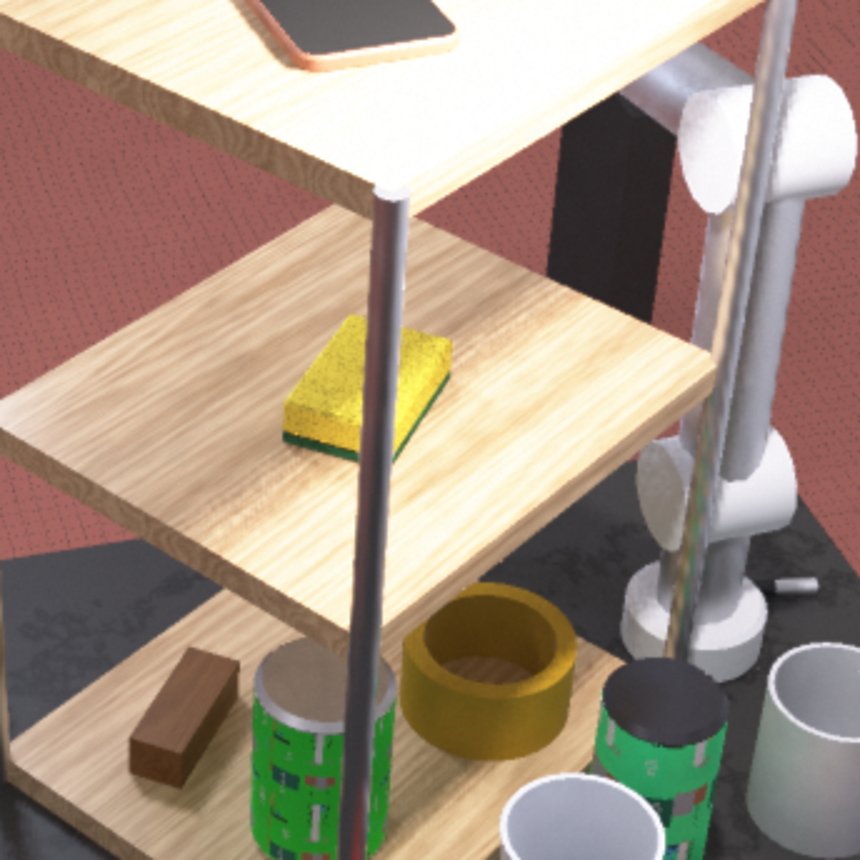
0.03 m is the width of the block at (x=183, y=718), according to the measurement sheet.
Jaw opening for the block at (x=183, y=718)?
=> 0.03 m.
